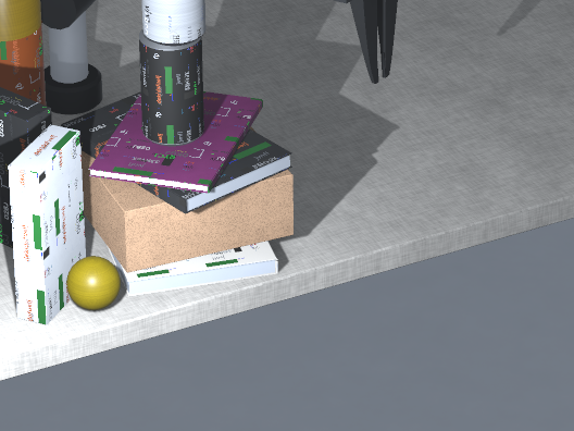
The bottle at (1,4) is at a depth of 3.64 m.
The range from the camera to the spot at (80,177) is 3.46 m.
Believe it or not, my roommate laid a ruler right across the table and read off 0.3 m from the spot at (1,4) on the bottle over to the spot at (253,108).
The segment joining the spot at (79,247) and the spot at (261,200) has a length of 0.2 m.
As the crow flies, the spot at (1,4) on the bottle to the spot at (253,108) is 0.3 m.
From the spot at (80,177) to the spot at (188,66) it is 0.16 m.
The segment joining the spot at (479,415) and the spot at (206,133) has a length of 1.51 m.
